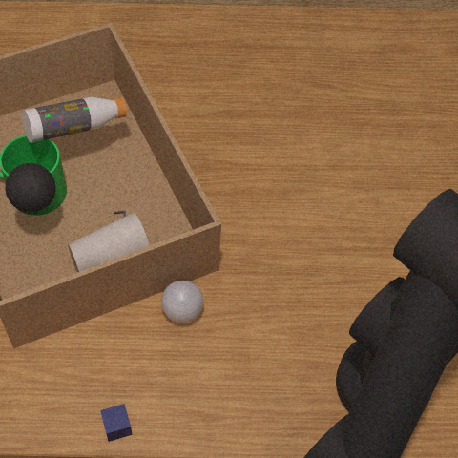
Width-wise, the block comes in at 1.2 inches.
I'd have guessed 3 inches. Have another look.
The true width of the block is 1.2 inches.
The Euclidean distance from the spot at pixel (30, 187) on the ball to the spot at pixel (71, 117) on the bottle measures 5.4 inches.
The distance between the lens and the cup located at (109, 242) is 43.3 inches.
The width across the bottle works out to 1.8 inches.
